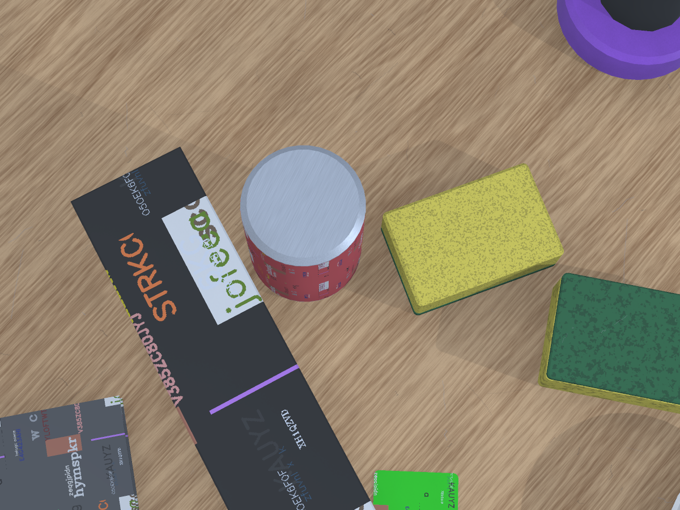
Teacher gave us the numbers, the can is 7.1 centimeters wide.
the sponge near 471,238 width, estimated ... 6.9 centimeters
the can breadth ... 7.1 centimeters
